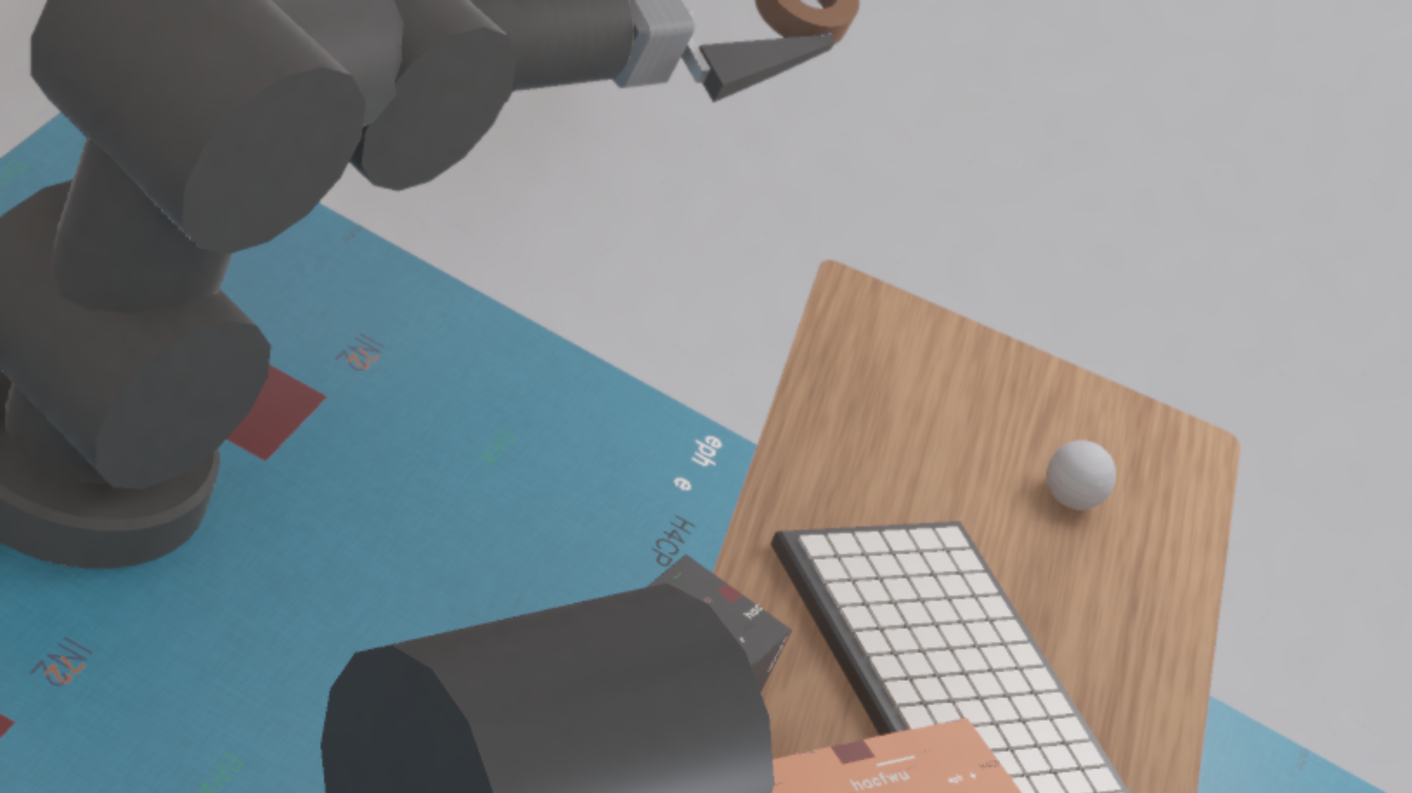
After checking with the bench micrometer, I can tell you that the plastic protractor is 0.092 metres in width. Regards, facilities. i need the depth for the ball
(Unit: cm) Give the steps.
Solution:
True span ≈ 4.1 cm
Endpoints: (1057, 499), (1105, 451)
Span in pixels = sqrt((1105 - 1057)^2 + (499 - 451)^2) = 68 px
Focal length ≈ 3020 px
Depth = focal length * true span / span in pixels = 3020 * 4.1 / 68 = 182.1 cm
